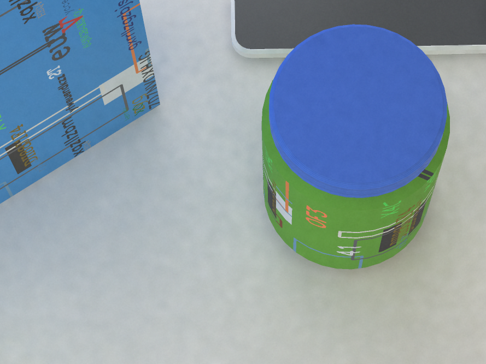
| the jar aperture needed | 7.9 centimeters. |
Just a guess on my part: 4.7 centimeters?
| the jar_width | 7.9 centimeters. |
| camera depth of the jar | 60.3 centimeters. |
